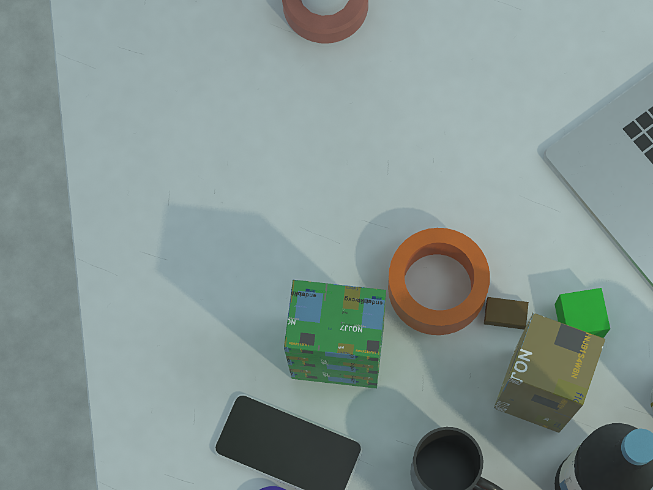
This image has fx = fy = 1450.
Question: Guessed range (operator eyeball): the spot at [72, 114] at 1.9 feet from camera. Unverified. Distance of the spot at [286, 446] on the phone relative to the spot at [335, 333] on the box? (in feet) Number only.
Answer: 0.6

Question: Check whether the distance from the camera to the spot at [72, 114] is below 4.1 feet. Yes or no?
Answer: No.

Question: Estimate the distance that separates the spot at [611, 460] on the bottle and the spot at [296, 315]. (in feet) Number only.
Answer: 1.1

